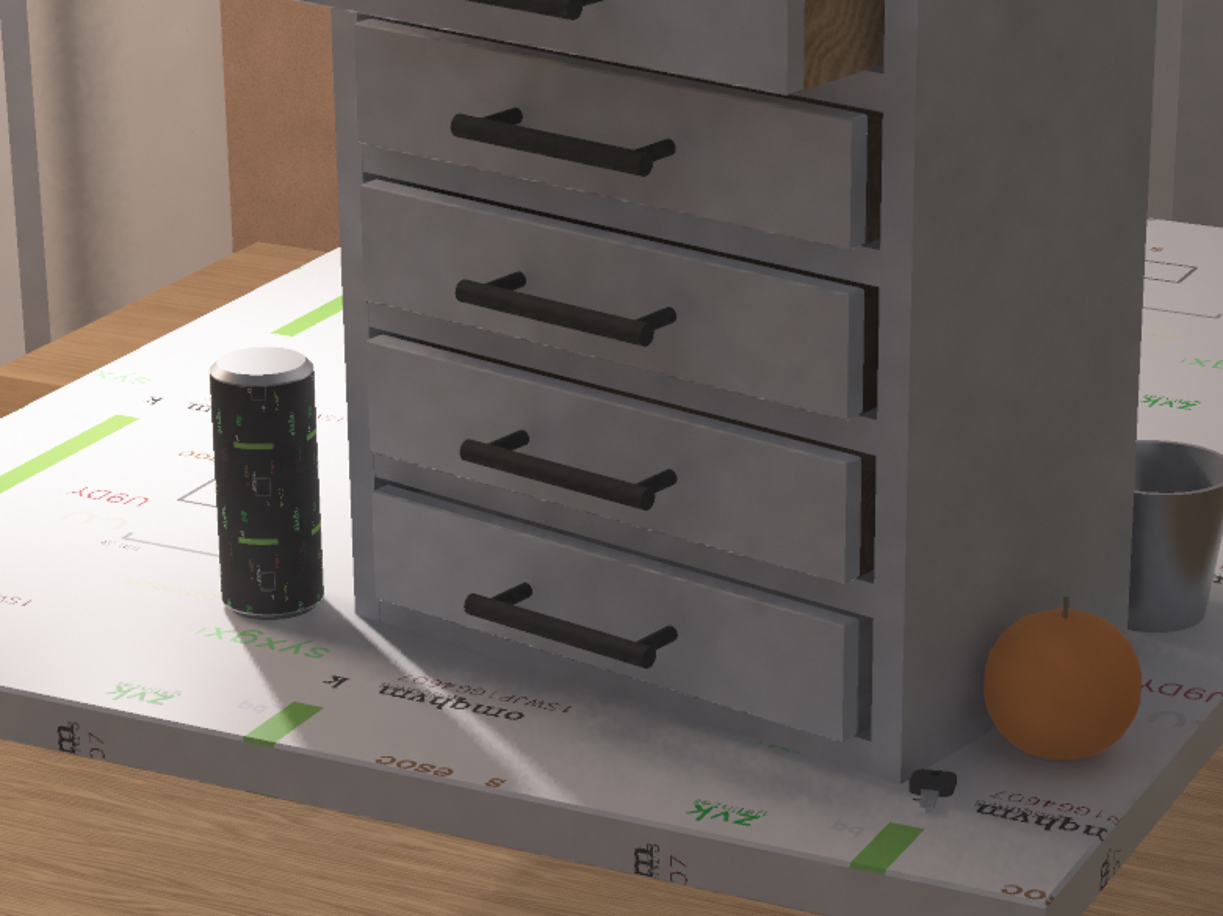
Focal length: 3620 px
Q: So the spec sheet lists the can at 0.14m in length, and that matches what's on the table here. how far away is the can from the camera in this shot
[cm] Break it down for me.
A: Physical span: about 14.0 cm (your figure)
Endpoints: (260, 346), (273, 618)
Apparent span = sqrt((273 - 260)^2 + (618 - 346)^2) = 272 px
Depth = focal length * physical span / apparent span = 3620 * 14.0 / 272 = 186.3 cm
